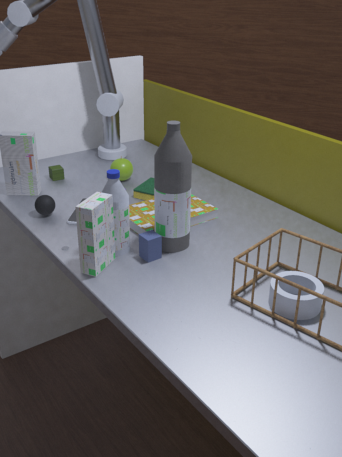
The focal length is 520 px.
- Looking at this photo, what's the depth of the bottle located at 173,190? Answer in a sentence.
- It's 120 cm away.
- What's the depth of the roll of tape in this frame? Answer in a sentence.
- I'd estimate 102.6 cm.
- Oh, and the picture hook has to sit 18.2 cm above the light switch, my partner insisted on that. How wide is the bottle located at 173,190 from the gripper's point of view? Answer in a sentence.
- It's about 8.4 cm across.
